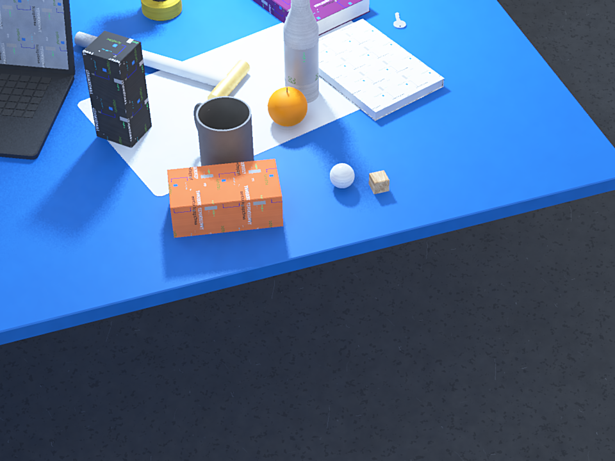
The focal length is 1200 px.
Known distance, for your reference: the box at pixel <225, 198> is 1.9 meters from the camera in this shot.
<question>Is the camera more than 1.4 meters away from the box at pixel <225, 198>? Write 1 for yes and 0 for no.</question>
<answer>1</answer>
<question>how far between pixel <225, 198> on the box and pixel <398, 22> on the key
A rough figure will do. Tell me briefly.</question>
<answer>0.7 meters</answer>
